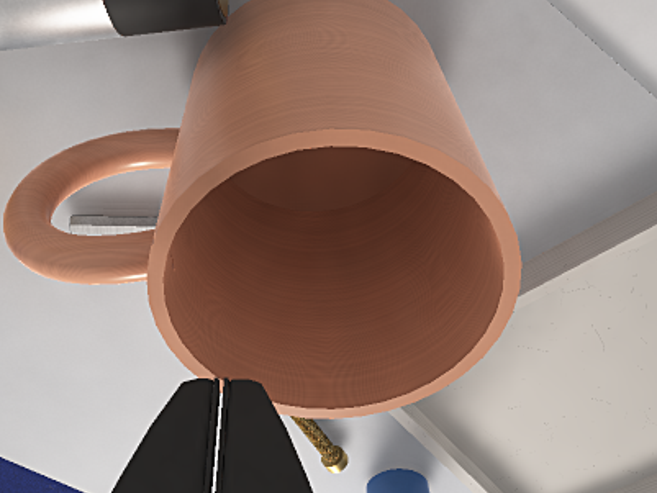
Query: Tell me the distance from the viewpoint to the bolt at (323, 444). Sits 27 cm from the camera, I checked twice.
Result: 27 cm.
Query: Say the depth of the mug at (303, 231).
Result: 20.3 cm.
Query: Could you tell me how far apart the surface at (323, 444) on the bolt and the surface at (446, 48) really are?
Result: 15.2 cm.
